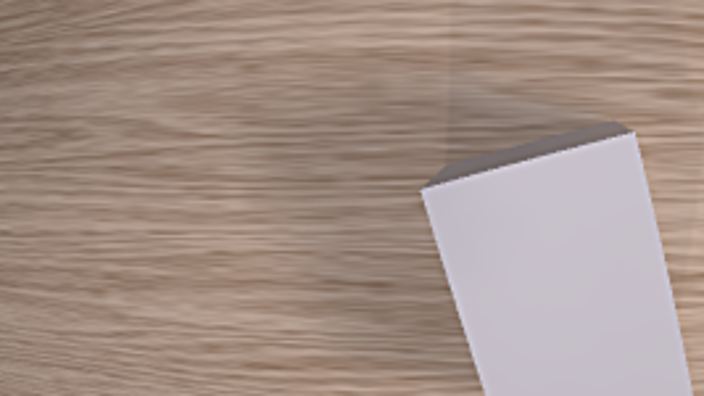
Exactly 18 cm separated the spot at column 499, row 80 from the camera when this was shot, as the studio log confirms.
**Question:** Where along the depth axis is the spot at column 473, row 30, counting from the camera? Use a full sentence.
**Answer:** Seen from the camera, the spot at column 473, row 30 lies at a depth of 18 cm.

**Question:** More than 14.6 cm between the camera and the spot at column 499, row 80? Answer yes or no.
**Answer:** Yes

